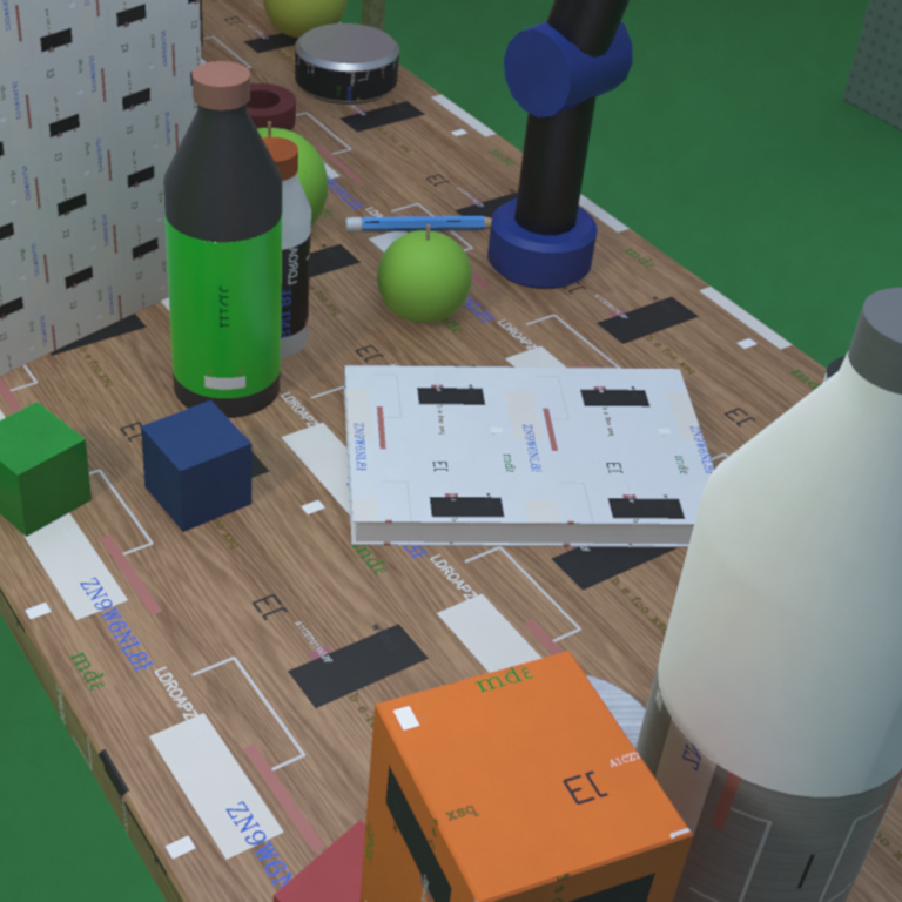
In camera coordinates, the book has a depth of 80.6 centimeters.
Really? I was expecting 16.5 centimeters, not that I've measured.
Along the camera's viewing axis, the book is 80.6 centimeters out.
